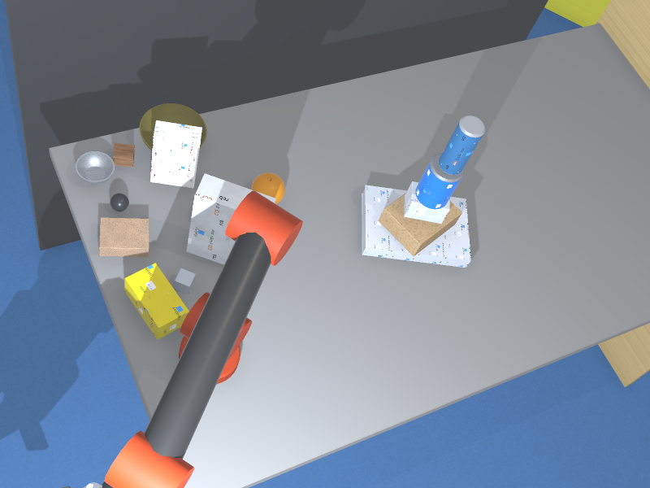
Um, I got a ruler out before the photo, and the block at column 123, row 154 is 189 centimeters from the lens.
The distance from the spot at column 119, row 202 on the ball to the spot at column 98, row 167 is 13 centimeters.
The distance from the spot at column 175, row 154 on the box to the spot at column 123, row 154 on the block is 14 centimeters.
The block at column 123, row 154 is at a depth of 189 centimeters.
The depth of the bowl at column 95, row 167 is 190 centimeters.
